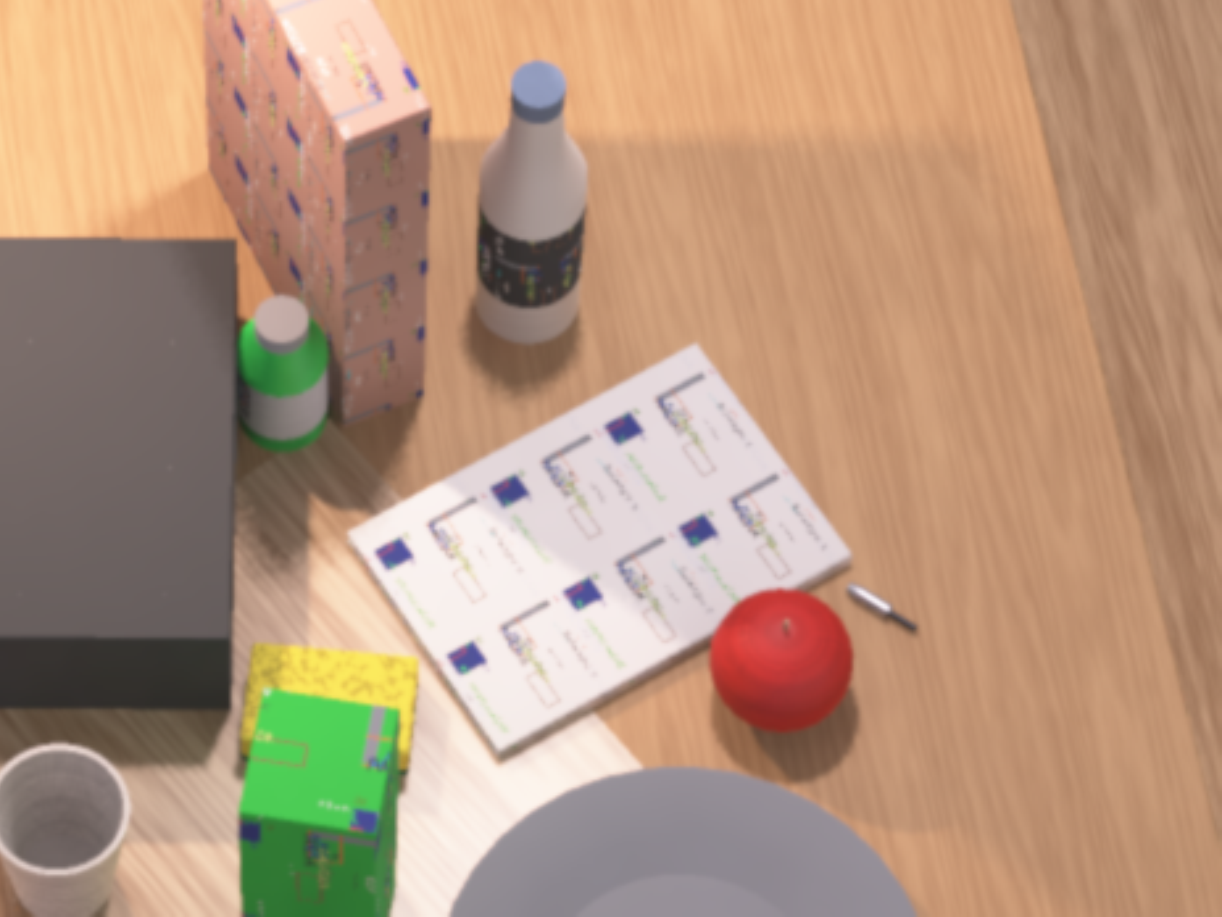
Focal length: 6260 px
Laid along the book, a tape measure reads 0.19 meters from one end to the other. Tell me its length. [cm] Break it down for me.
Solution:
Actual size = 19.0 cm (from the question)
No estimate is needed, so the answer is 19.0 cm.
